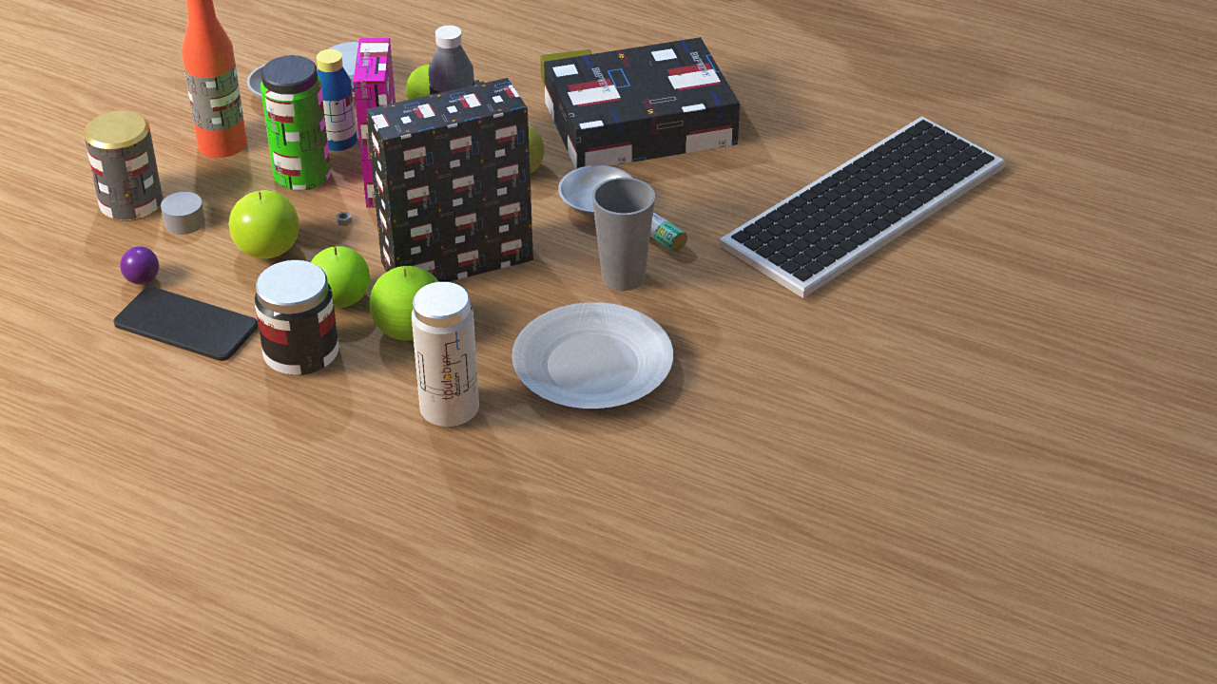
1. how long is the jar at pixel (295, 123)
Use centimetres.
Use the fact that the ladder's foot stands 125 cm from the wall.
16
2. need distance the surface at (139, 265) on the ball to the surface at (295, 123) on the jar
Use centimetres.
25
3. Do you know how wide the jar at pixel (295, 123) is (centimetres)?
7
